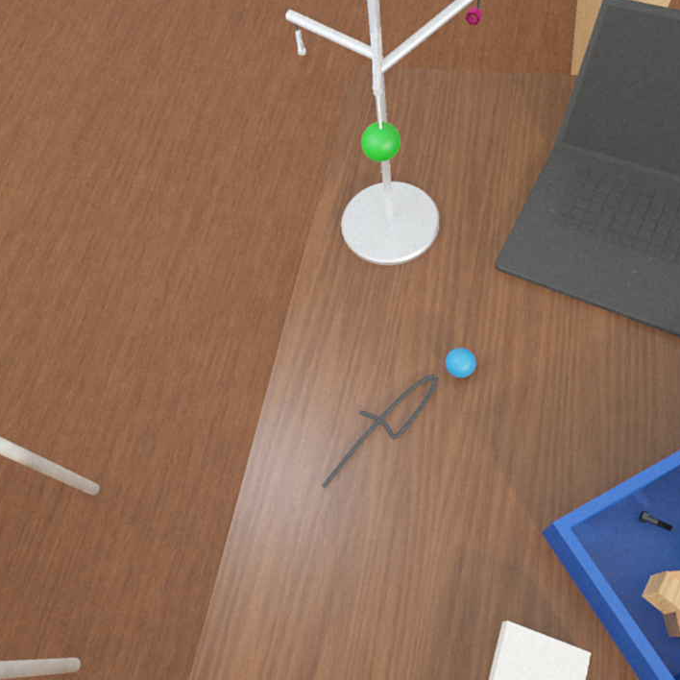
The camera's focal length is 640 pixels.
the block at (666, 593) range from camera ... 65.9 centimetres.
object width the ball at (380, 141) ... 4.1 centimetres.
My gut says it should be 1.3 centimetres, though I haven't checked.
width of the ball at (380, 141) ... 4.1 centimetres.
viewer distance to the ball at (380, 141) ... 68.8 centimetres.
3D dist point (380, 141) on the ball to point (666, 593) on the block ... 55.5 centimetres.
